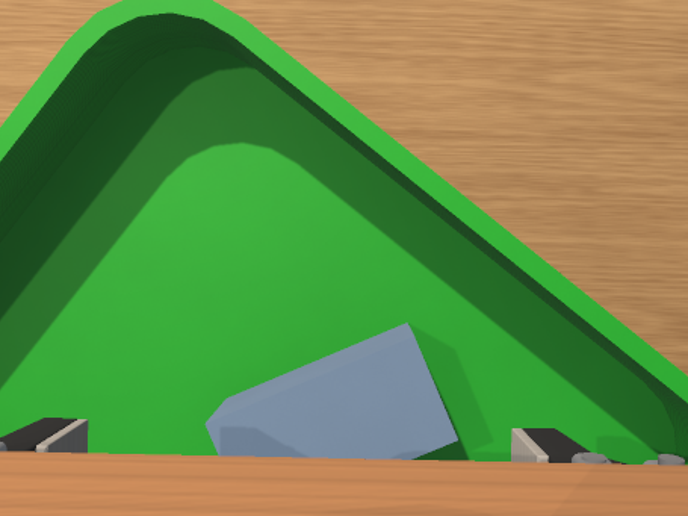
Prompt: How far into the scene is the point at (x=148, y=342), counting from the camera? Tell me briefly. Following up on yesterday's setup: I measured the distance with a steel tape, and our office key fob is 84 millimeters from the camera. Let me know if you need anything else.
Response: Roughly 217 millimeters from the viewpoint.

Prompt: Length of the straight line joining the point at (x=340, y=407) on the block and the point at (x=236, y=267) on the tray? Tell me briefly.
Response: They're about 67 millimeters apart.

